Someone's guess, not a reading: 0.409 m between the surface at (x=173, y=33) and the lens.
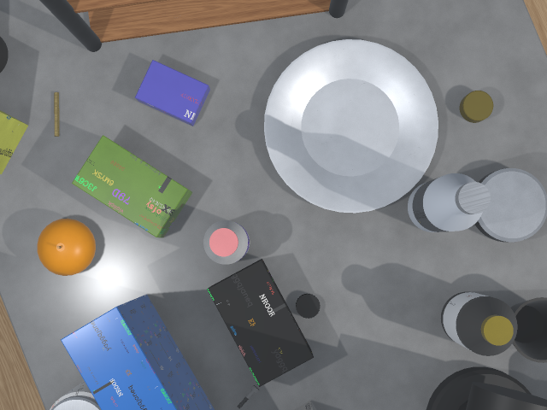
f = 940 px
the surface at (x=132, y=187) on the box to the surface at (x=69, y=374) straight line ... 0.241 m
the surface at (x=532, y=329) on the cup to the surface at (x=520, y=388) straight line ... 0.074 m
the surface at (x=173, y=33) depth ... 1.114 m
